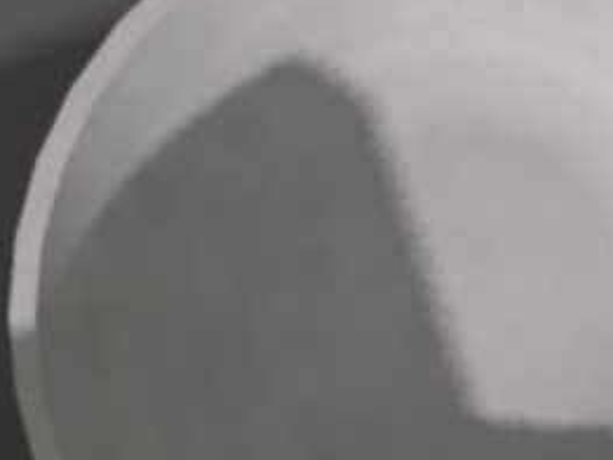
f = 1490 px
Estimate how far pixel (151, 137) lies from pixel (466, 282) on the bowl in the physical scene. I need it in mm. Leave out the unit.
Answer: 47
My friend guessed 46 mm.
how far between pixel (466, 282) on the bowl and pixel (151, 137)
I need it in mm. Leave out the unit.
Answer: 47
